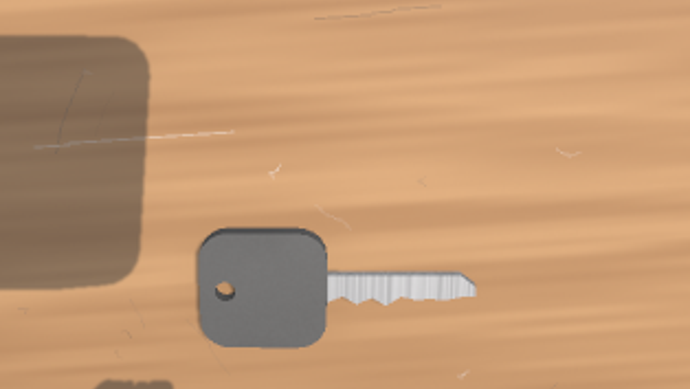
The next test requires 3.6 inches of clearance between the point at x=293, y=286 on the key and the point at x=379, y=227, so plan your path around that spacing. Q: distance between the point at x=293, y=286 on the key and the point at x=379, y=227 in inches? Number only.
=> 0.8
